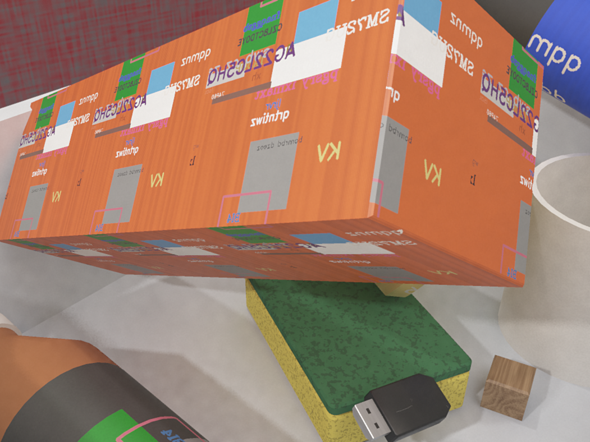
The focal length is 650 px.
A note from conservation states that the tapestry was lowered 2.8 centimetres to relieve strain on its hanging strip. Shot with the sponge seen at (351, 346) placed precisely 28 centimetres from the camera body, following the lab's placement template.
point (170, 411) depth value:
22.6 centimetres.
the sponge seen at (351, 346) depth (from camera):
28 centimetres.
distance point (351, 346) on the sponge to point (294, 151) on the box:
14.8 centimetres.
